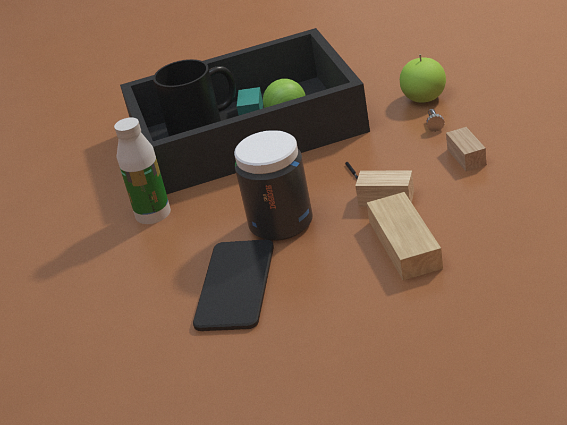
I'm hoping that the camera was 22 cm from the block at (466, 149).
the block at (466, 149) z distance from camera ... 127 cm
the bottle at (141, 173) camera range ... 126 cm
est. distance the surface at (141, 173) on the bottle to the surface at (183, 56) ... 47 cm
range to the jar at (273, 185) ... 117 cm
